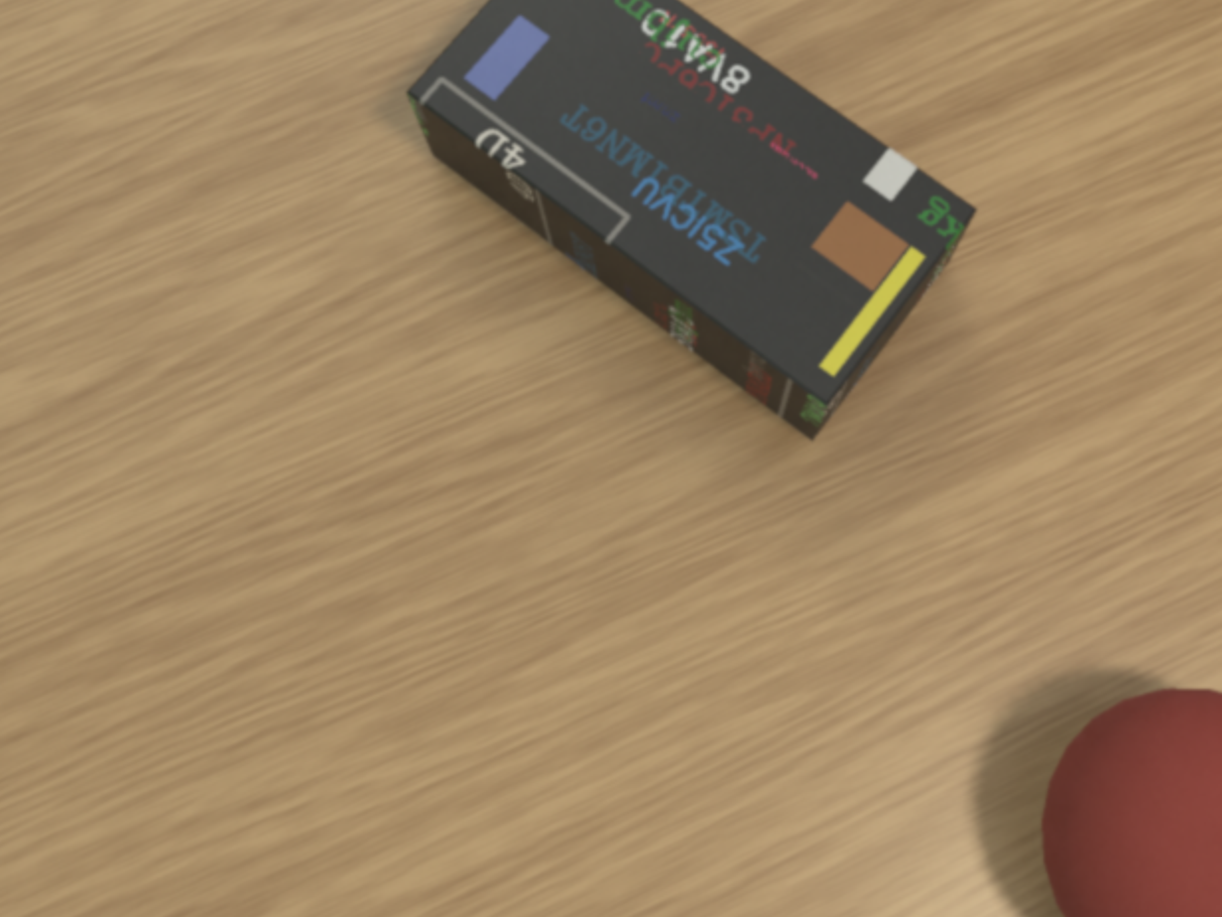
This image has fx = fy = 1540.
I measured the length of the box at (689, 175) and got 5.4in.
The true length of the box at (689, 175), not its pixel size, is 5.4in.
